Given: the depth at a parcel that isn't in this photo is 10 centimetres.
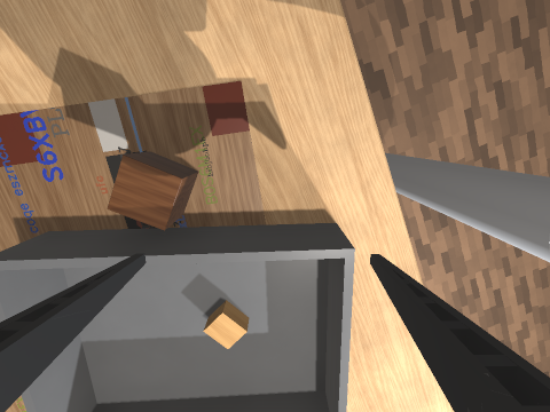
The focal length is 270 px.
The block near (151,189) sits 20.8 centimetres from the camera.
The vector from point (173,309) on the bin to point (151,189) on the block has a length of 14.1 centimetres.
